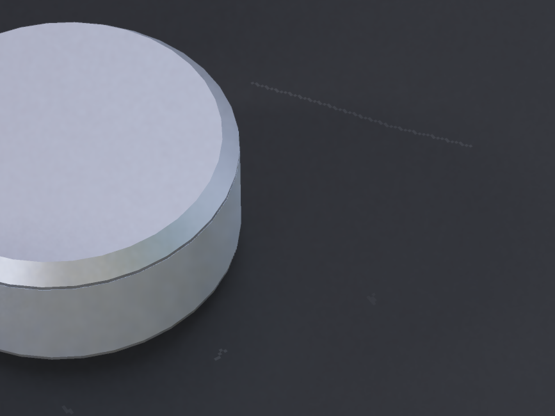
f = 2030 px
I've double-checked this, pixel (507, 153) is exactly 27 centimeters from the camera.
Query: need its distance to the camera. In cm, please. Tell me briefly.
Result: 27 centimeters.
